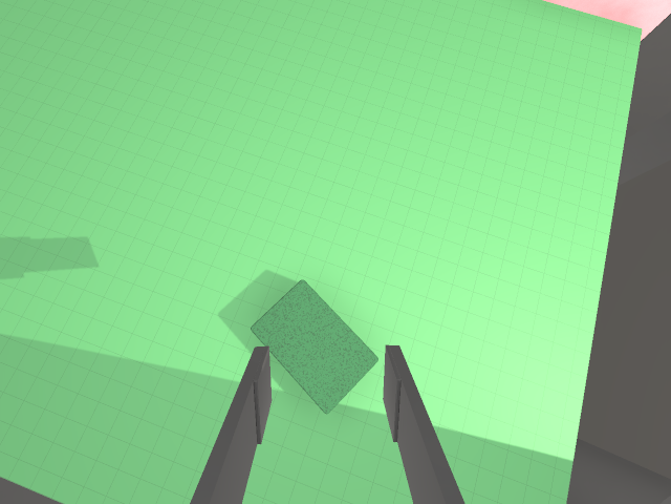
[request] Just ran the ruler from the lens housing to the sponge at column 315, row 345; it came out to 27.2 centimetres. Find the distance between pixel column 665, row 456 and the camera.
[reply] Approx. 43.5 centimetres
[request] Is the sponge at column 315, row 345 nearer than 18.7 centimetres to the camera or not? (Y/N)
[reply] N
